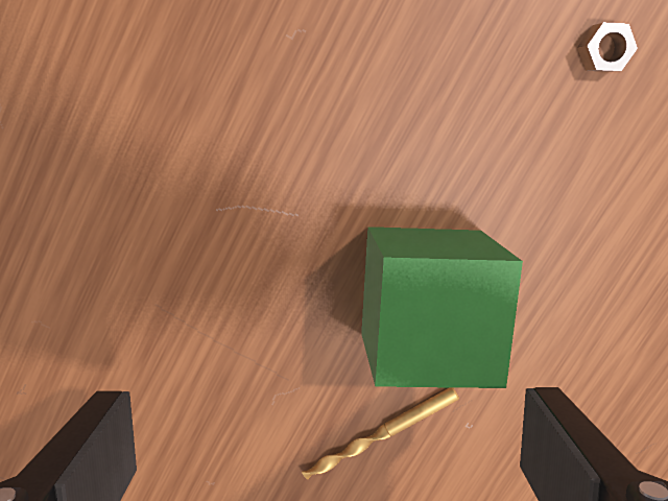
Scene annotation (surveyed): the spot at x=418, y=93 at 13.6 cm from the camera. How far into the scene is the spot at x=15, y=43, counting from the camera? ~12.8 cm
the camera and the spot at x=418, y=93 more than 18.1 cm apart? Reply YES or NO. NO
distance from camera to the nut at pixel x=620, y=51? ~13.3 cm
